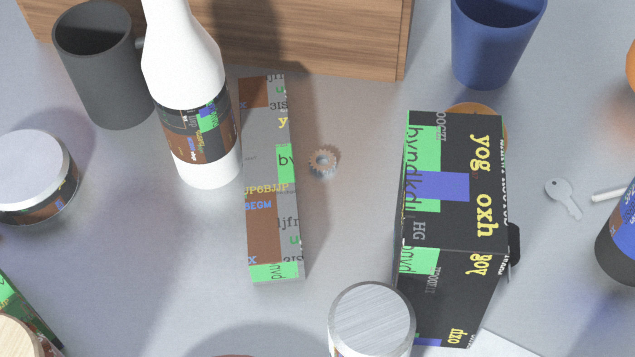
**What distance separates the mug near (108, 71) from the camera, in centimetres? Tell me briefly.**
About 61.5 centimeters from the camera.

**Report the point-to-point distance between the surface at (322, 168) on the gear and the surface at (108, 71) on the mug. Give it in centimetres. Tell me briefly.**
~20.2 centimeters

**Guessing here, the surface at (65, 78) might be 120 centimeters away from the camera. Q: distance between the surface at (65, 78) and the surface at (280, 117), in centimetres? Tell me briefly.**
Just about 23.8 centimeters.

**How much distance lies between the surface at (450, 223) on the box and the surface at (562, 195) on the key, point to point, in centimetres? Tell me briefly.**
It comes to 23.6 centimeters.

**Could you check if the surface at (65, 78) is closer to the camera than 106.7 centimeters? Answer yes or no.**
Yes.

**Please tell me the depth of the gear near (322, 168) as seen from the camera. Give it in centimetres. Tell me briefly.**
It's 64.1 centimeters away.

